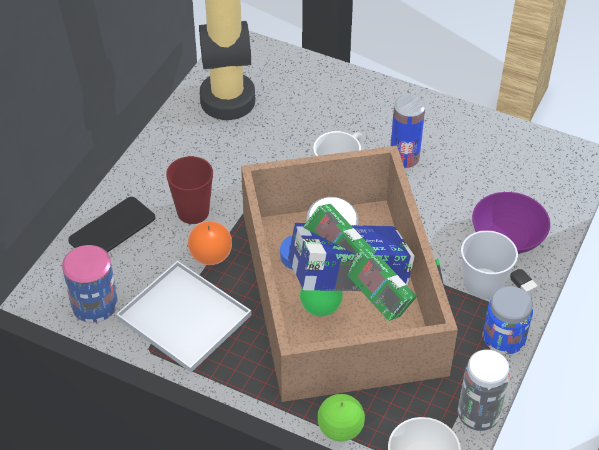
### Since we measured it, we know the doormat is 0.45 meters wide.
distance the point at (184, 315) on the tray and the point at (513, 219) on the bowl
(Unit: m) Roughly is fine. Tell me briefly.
Roughly 0.6 meters.

